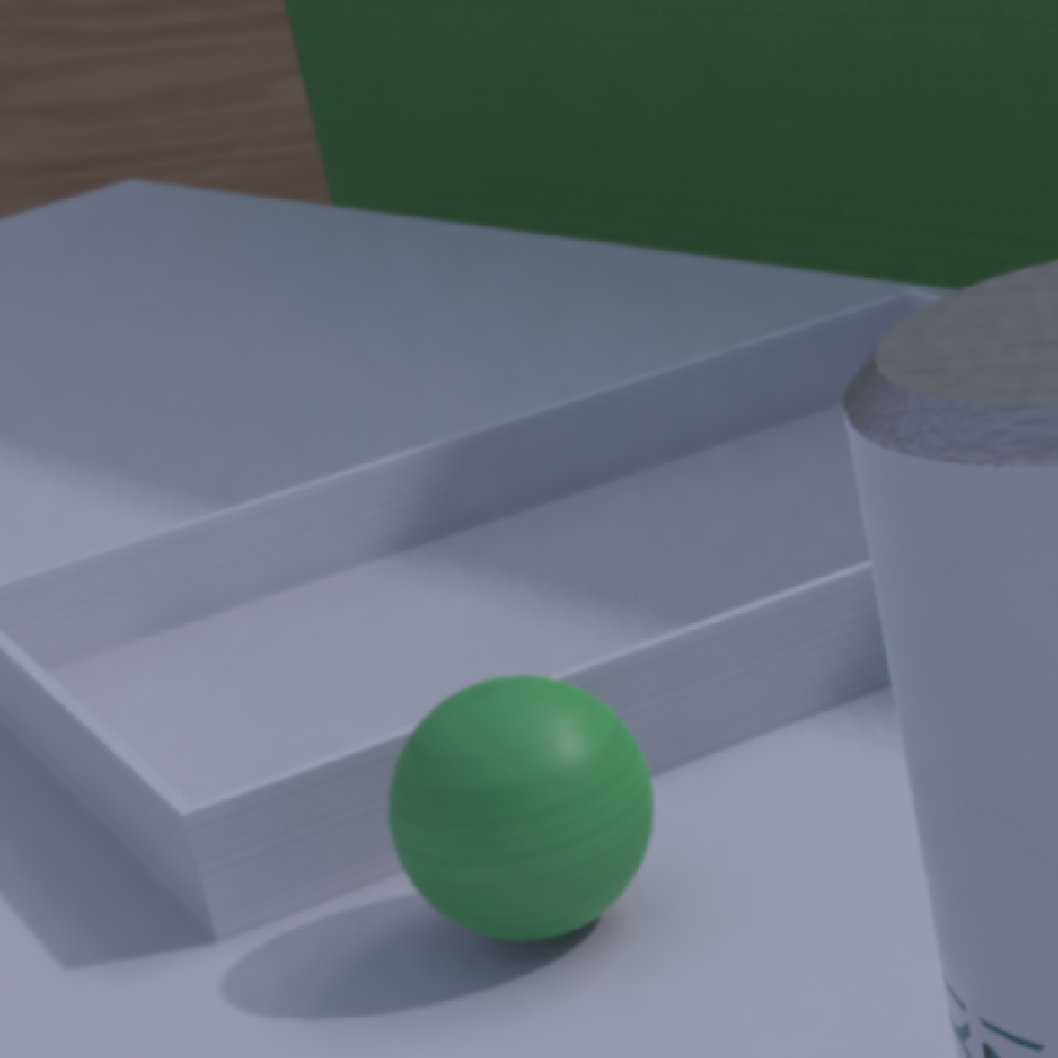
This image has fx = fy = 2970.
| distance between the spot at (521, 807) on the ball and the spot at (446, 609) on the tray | 179 mm |
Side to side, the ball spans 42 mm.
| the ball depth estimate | 463 mm |
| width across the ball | 42 mm |
